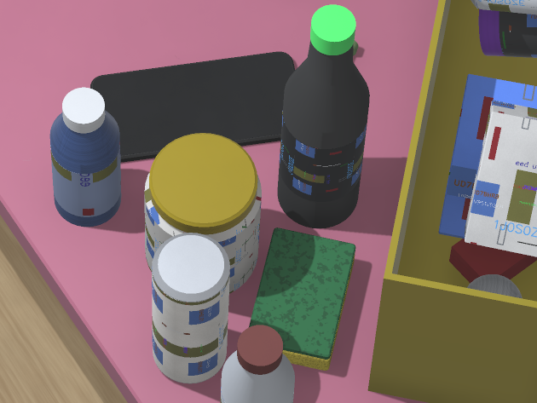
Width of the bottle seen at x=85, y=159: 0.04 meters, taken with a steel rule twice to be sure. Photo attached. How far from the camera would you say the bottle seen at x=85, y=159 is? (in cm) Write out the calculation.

Real span = 4.0 cm (as stated)
Endpoints: (51, 158), (119, 156)
Span in the image = √((119 − 51)² + (158 − 156)²) = 68 px
Focal length ≈ 2810 px
Depth = focal length × real span / span in the image = 2810 × 4.0 / 68 = 165.3 cm
